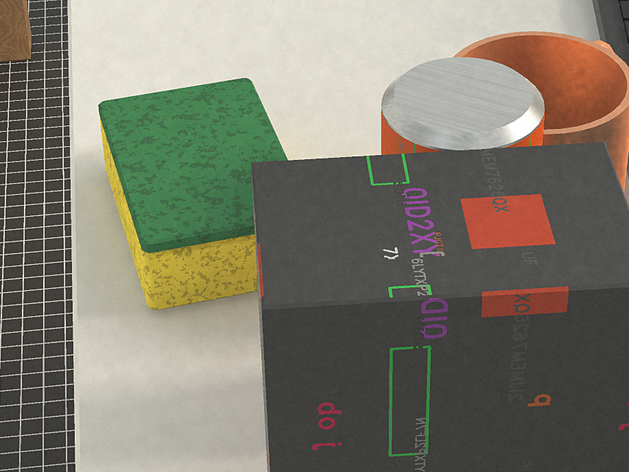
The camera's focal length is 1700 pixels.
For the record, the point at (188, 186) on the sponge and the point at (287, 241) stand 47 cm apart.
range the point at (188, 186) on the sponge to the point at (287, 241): 47 cm
